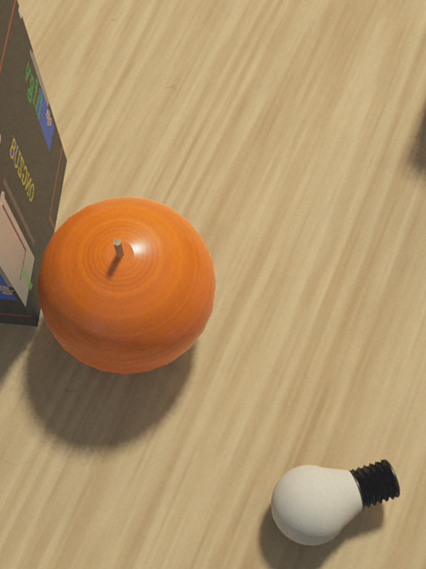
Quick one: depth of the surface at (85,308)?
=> Around 26.4 centimetres
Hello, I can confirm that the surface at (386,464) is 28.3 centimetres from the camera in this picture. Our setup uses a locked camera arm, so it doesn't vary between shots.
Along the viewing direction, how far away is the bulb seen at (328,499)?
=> Around 27.1 centimetres
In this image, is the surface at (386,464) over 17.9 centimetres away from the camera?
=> Yes
